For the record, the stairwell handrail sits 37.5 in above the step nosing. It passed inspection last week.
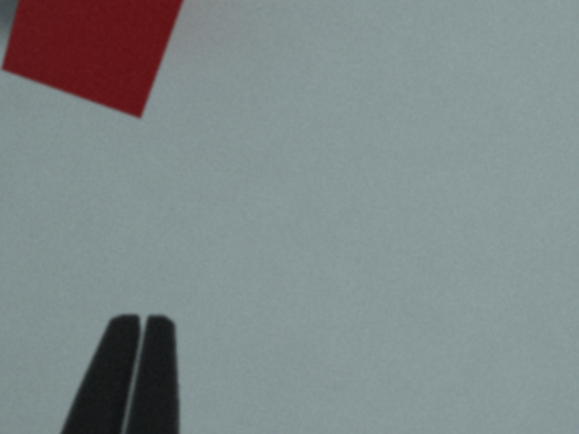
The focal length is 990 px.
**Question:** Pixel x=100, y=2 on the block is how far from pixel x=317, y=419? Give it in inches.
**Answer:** I'd say 5.7 in.

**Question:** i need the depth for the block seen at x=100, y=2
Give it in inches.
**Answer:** 7.1 in or so.

